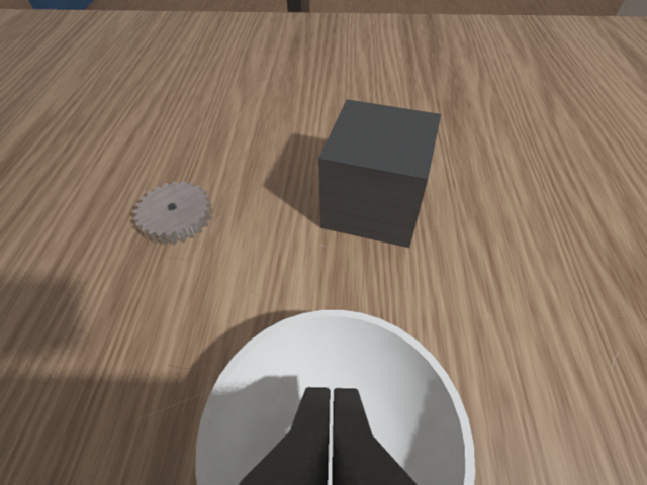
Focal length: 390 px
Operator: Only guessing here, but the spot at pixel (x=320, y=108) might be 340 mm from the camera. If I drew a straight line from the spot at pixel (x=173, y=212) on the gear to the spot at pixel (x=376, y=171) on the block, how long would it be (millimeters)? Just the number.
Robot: 122
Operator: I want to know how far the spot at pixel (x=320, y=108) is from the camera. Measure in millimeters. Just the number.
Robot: 306
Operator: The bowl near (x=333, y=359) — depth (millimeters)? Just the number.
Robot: 172
